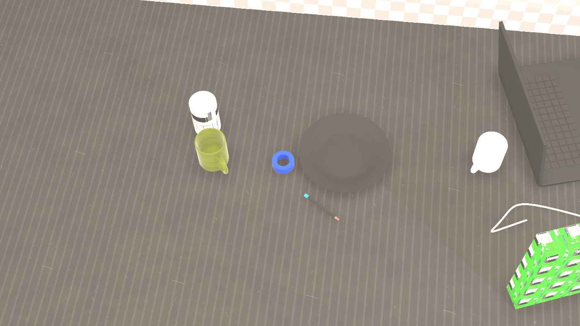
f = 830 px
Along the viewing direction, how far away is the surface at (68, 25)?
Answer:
2.25 m or so.
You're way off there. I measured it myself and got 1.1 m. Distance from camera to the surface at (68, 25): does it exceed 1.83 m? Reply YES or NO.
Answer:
NO
